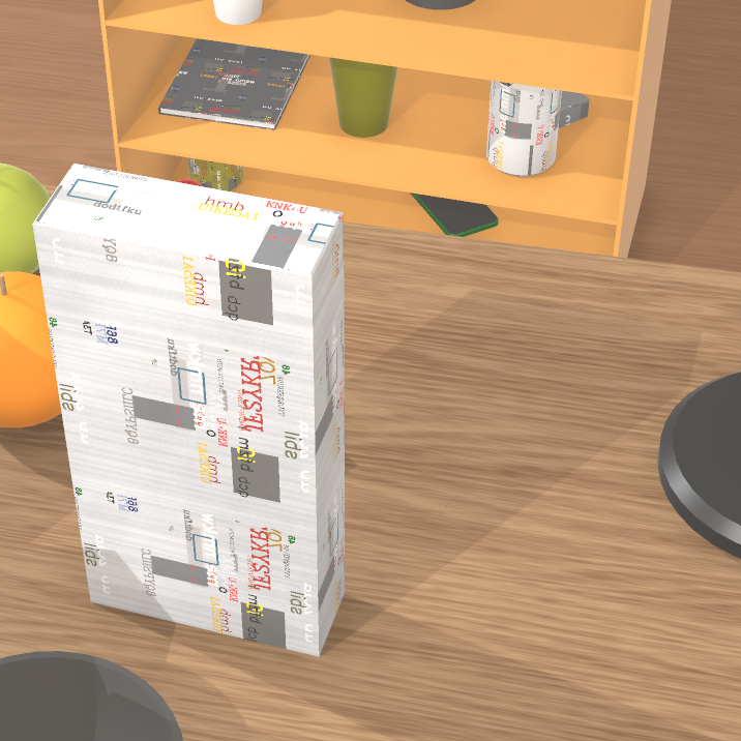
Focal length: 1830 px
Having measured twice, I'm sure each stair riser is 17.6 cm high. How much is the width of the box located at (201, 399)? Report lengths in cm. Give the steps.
Depth ≈ 66.5 cm
Opposite edges: (61, 410), (344, 410)
Size in the image = 344 - 61 = 283 px
Actual size = depth · size in the image / focal length = 66.5 · 283 / 1830 = 10.3 cm
